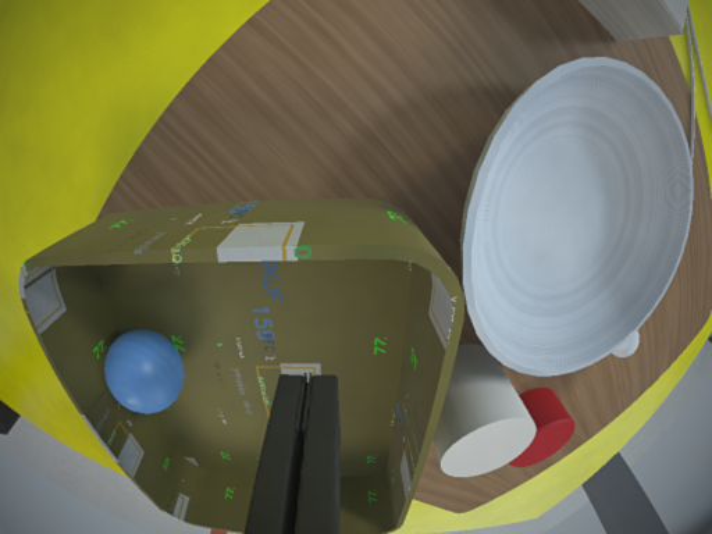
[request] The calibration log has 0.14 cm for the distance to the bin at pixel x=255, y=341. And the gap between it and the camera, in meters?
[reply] I think there's been a mix-up: it looks like 0.14 meters, not 0.14 cm.
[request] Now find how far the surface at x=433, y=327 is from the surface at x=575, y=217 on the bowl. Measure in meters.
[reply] around 0.091 meters
